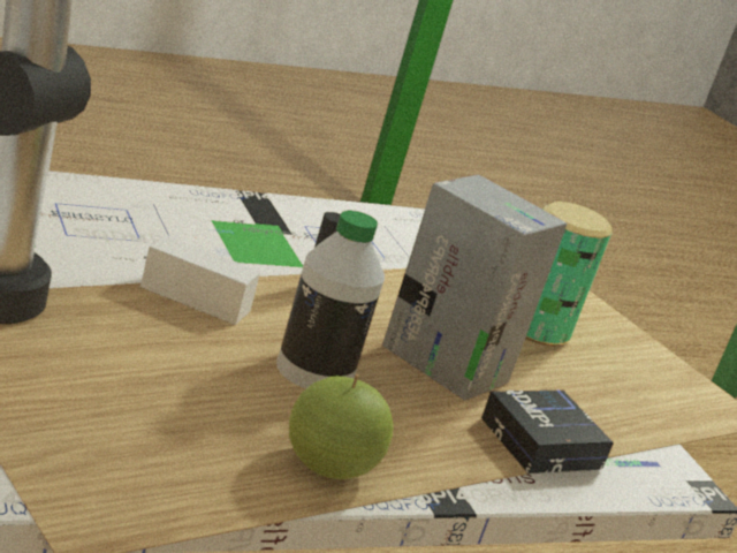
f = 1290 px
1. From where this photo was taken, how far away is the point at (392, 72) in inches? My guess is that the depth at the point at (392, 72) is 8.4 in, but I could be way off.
It's 162.4 in away.
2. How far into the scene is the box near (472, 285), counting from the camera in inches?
41.1 in from the camera.
